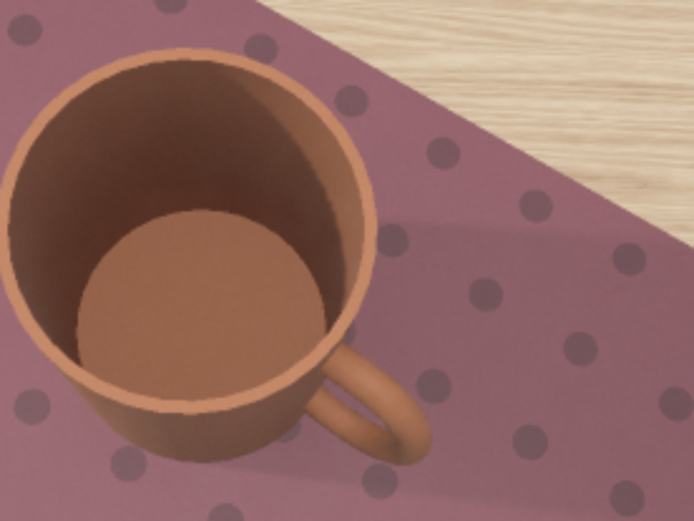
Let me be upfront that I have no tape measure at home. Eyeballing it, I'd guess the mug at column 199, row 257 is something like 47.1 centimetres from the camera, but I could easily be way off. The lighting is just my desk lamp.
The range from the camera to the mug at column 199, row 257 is 36.3 centimetres.
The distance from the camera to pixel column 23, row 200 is 26 centimetres.
